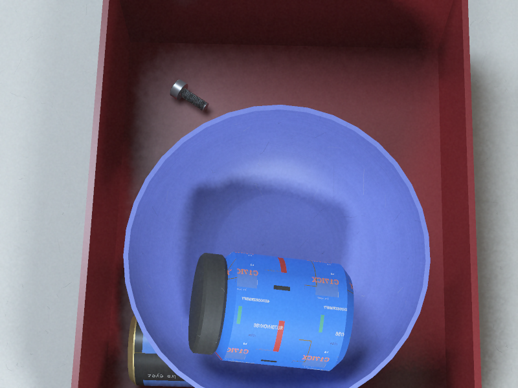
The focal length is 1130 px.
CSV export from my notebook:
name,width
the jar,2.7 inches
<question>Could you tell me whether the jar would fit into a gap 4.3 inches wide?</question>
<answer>yes</answer>
